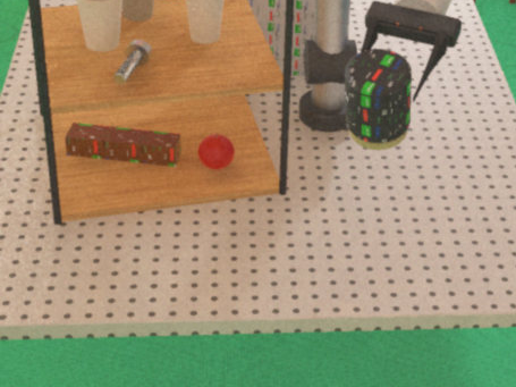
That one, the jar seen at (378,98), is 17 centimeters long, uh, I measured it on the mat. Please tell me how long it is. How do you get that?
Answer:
Physical size = 17.0 cm (given)
No estimate is needed, so the answer is 17.0 cm.
